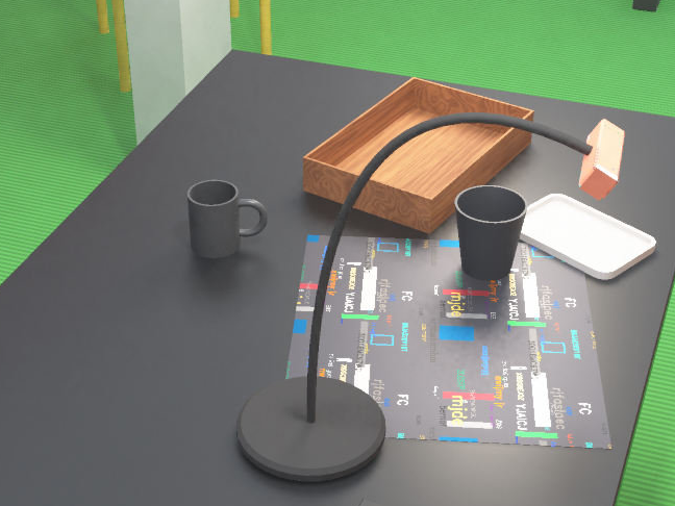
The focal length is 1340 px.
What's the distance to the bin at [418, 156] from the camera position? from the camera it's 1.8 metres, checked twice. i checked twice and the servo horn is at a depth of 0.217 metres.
That's 1.8 metres.
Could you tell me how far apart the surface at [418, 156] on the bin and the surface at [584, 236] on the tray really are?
It comes to 0.275 metres.
